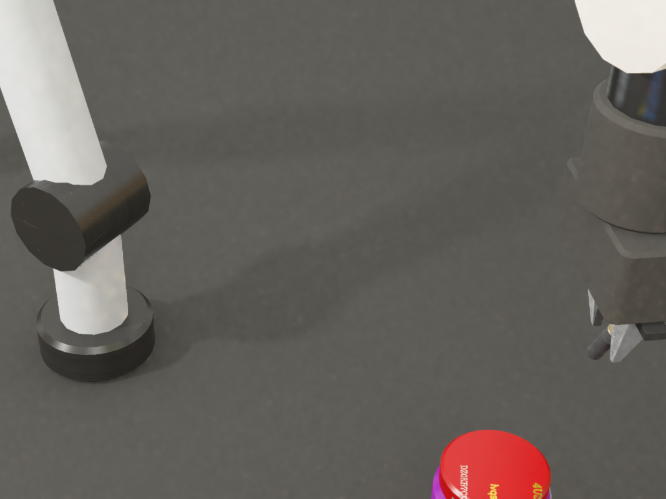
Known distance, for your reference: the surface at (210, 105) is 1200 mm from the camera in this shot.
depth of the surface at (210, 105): 1200 mm
